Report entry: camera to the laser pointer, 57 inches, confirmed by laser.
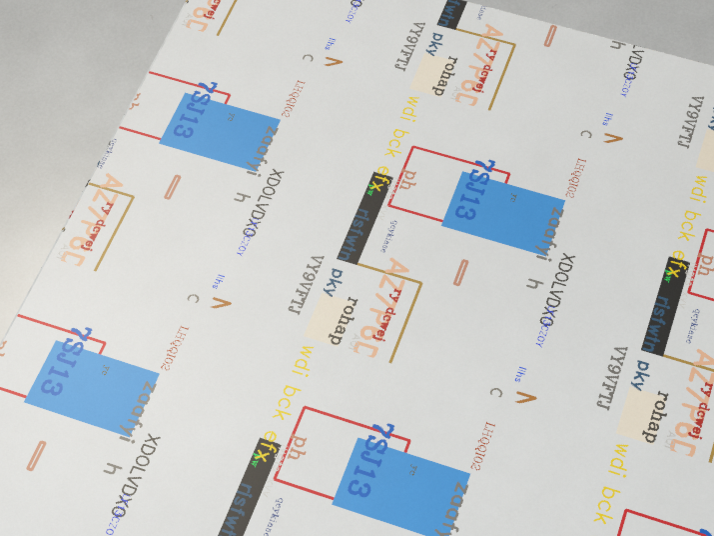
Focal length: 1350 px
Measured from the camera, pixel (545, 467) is 10.5 inches away.
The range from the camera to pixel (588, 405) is 10.7 inches.
